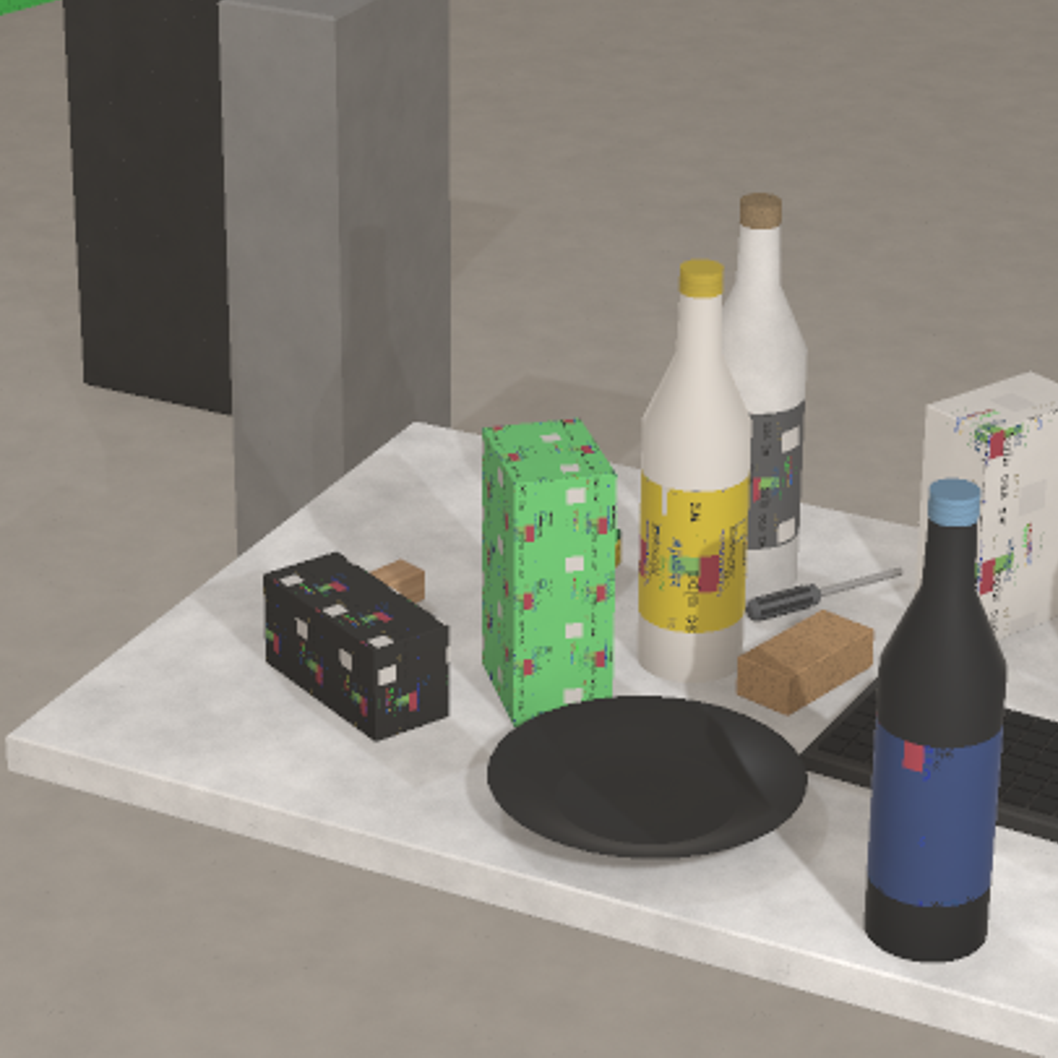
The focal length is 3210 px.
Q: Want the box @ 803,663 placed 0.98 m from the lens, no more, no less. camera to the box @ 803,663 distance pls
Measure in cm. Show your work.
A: Real size: about 5.2 cm
Endpoints: (787, 631), (824, 695)
Apparent size = sqrt((824 - 787)^2 + (695 - 631)^2) = 74 px
Distance from the camera = focal length * real size / apparent size = 3210 * 5.2 / 74 = 225.6 cm
